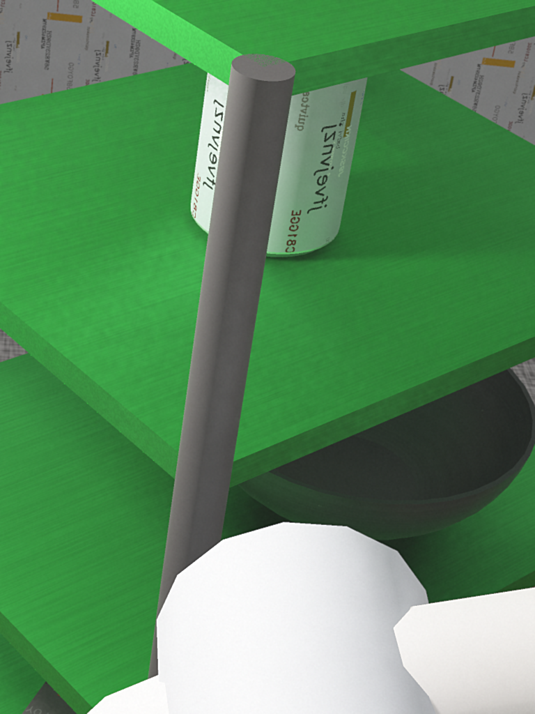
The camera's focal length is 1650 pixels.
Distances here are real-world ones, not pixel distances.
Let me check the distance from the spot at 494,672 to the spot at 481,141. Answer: 45 centimetres
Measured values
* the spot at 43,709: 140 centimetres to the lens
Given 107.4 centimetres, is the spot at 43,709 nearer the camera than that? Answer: no
